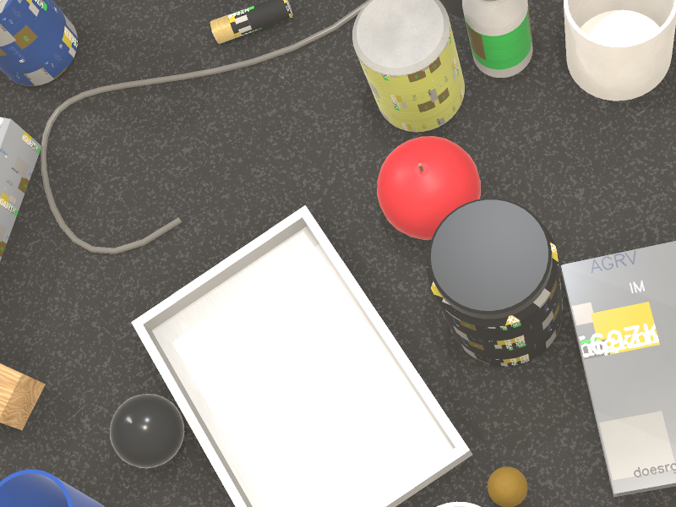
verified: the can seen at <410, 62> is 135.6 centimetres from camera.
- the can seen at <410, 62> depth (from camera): 135.6 centimetres
